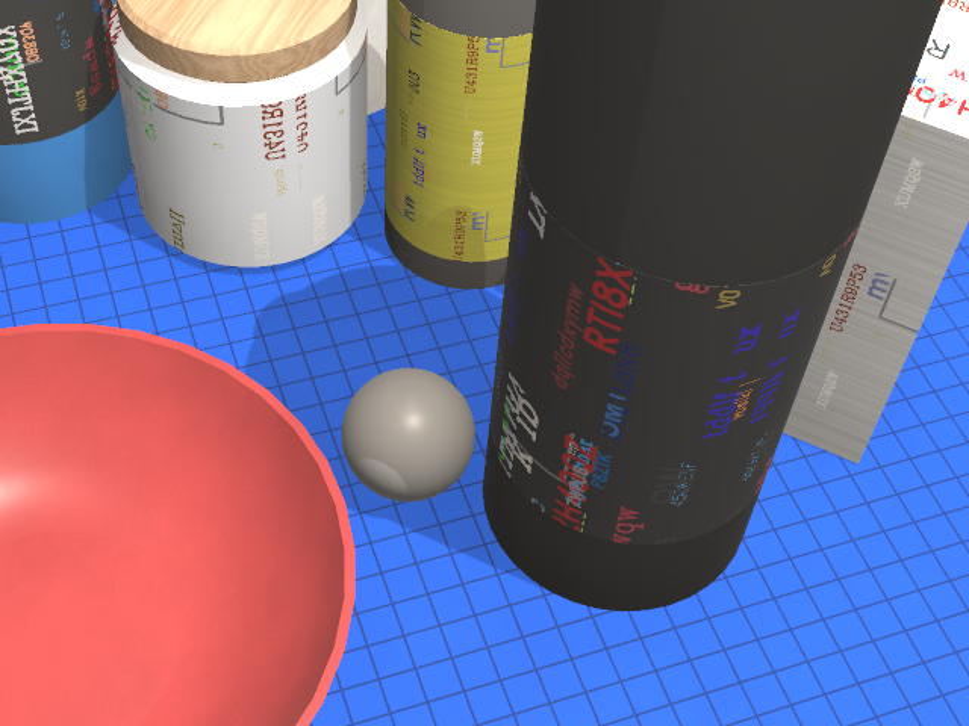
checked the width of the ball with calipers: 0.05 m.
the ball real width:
0.05 m
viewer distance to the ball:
0.55 m
